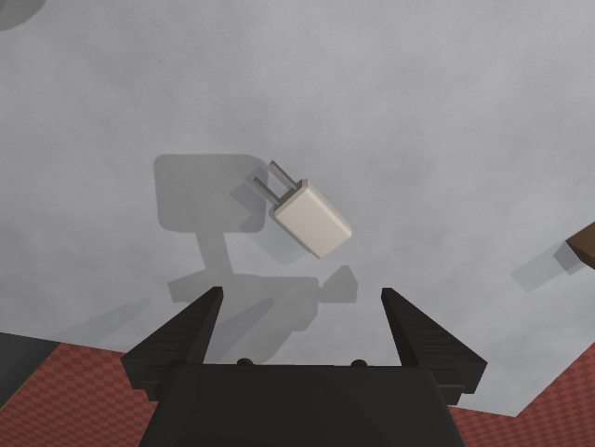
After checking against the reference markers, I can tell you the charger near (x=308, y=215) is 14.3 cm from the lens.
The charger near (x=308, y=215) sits 14.3 cm from the camera.
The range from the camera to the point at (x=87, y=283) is 18.6 cm.
